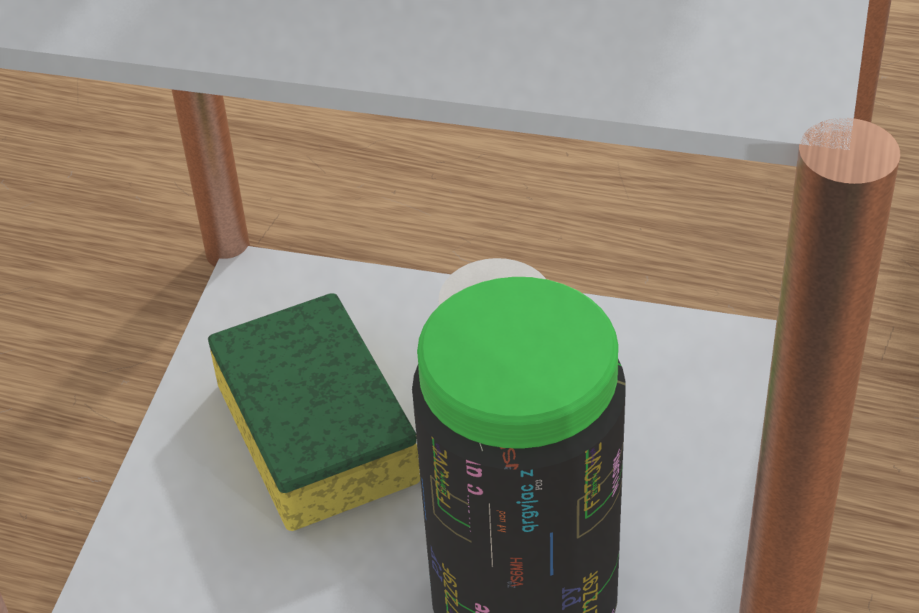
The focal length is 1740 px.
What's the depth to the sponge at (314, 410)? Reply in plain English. The camera is 67.6 centimetres from the sponge at (314, 410).
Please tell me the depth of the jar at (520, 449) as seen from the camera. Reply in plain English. Estimated at 53.6 centimetres.
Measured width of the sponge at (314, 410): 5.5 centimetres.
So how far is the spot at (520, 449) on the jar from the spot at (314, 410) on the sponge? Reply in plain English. 14.6 centimetres
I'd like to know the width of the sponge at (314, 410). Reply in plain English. 5.5 centimetres wide.
